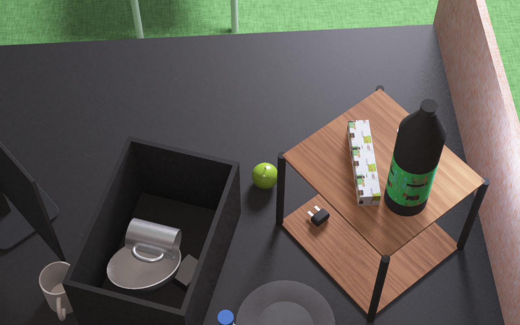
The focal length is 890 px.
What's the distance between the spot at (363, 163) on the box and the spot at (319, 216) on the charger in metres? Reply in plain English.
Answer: Approximately 0.31 m.
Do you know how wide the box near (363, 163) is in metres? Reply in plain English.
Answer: Probably around 0.05 m.
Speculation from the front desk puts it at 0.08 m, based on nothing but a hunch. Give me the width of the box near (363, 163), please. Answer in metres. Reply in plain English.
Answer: Somewhere near 0.05 m.
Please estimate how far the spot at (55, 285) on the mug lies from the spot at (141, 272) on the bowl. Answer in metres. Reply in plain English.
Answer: It's about 0.2 m.
